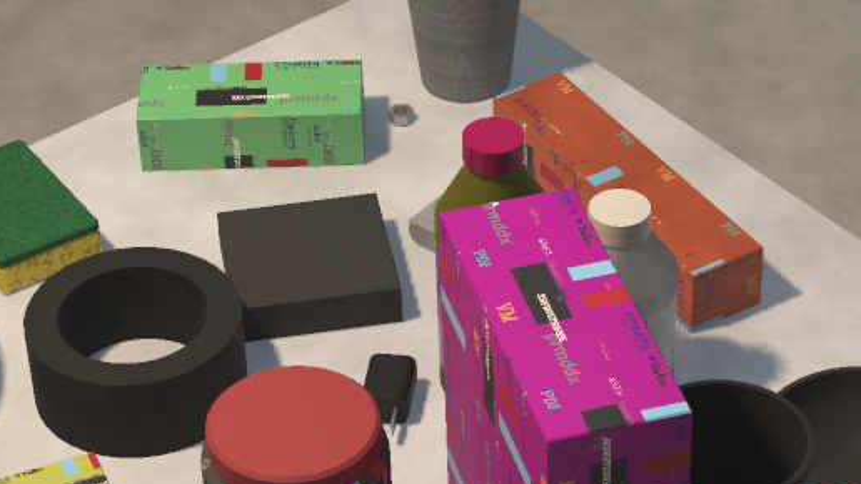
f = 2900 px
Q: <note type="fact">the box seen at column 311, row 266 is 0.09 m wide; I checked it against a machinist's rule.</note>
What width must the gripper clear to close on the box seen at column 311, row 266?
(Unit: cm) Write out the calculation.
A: Physical size = 9.0 cm (as stated)
Answer: 9.0 cm
